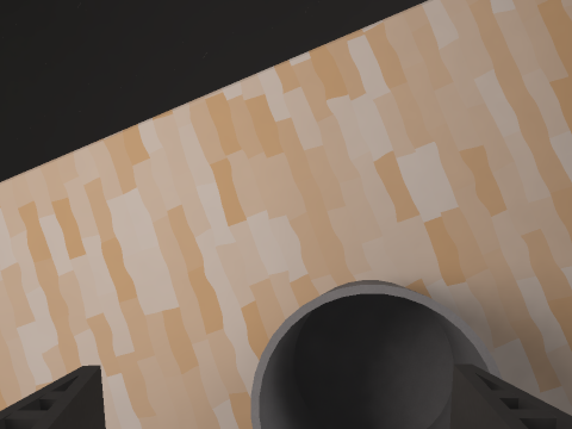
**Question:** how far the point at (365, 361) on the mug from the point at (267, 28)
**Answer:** Roughly 96.5 centimetres

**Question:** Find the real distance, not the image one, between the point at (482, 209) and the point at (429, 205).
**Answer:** Roughly 2.5 centimetres

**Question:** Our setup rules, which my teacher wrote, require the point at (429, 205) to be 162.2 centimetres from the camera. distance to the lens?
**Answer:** Roughly 30.3 centimetres

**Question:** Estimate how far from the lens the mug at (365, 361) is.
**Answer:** Roughly 29.6 centimetres

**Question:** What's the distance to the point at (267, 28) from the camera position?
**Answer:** Roughly 114.9 centimetres

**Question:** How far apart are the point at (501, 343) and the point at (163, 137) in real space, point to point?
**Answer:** Roughly 20.7 centimetres

